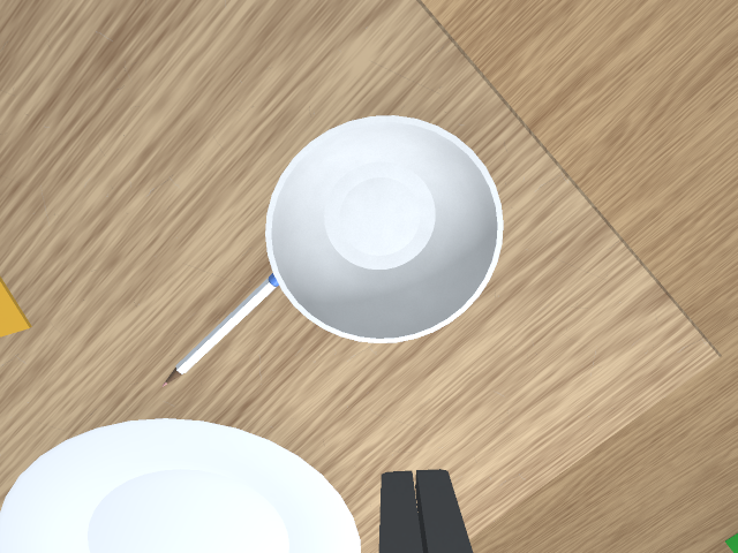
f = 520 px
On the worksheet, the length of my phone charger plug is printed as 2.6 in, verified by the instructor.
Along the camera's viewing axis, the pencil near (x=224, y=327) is 13 in out.
